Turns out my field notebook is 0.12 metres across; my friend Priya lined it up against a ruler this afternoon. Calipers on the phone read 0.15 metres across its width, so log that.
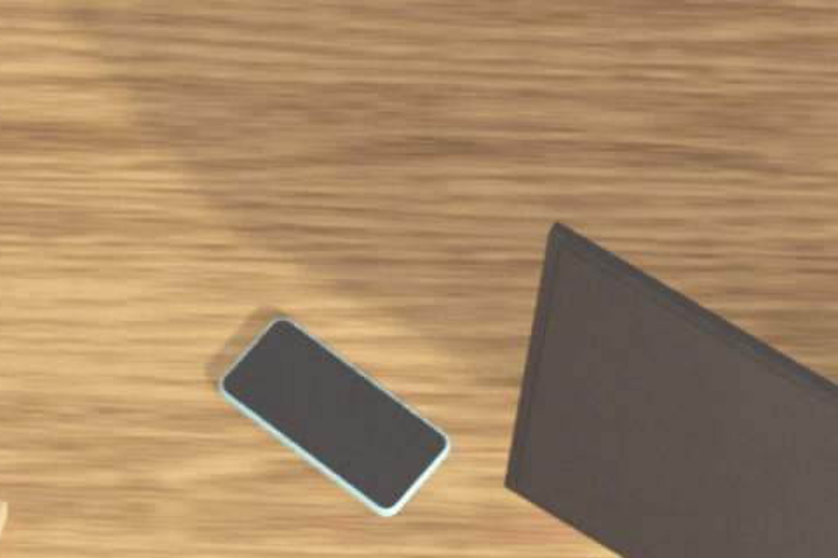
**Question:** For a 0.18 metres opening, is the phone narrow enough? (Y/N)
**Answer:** Y

